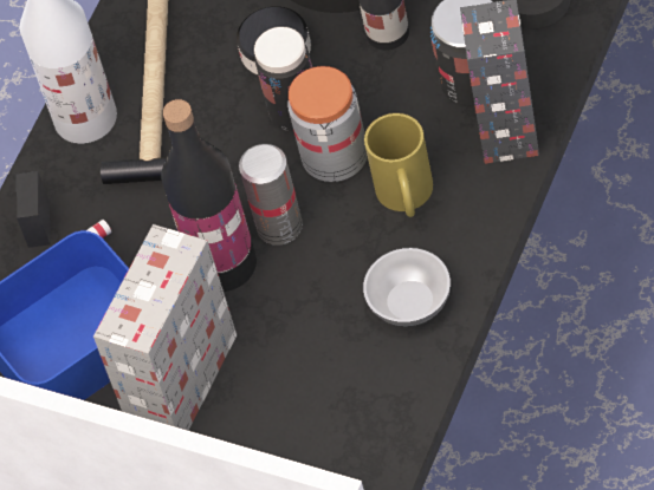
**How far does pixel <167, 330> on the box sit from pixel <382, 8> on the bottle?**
About 1.8 feet, straight-line.

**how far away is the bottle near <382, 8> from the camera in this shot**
That's 11.9 feet.

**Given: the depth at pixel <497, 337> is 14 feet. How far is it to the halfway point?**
It works out to 7 feet.

